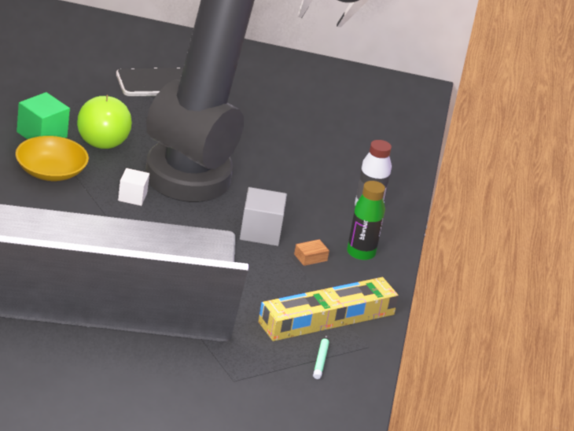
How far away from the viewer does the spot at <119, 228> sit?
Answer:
2.57 metres
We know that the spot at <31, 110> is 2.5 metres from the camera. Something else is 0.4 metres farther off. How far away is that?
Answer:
2.9 metres
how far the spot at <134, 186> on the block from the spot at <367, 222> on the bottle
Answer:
0.31 metres
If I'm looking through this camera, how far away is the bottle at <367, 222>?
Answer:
2.37 metres
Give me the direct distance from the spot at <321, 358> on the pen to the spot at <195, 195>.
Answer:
0.35 metres
